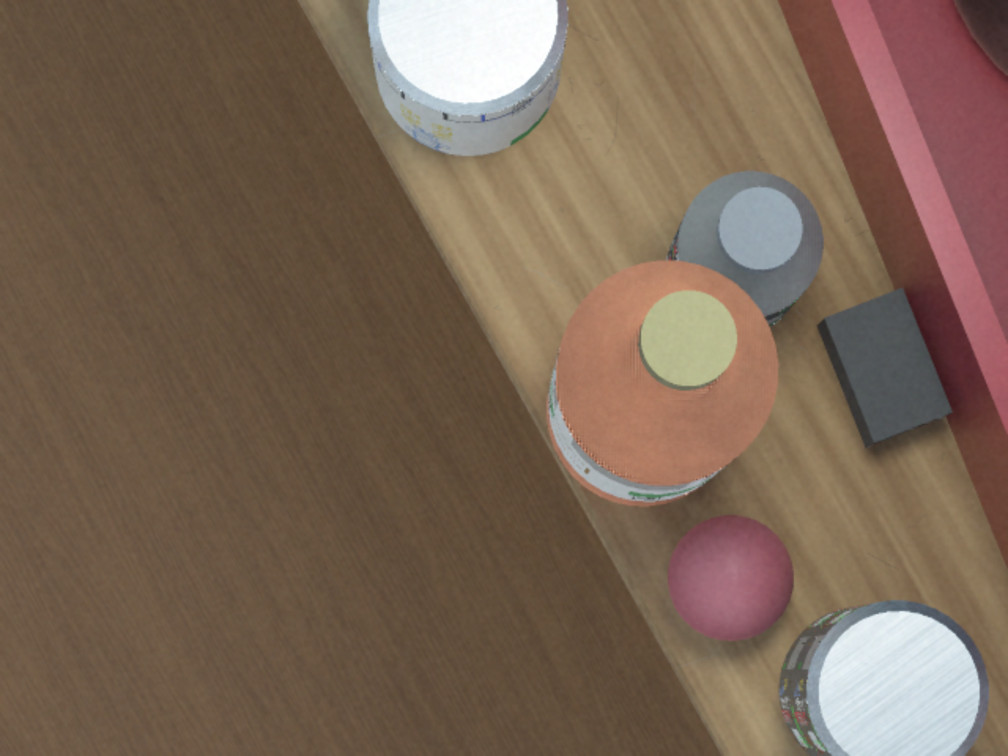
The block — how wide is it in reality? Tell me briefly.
Somewhere near 35 mm.
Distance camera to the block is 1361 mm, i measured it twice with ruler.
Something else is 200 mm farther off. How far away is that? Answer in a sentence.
That would be 1561 mm.
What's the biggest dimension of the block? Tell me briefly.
52 mm end to end.
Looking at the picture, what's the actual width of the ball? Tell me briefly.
48 mm
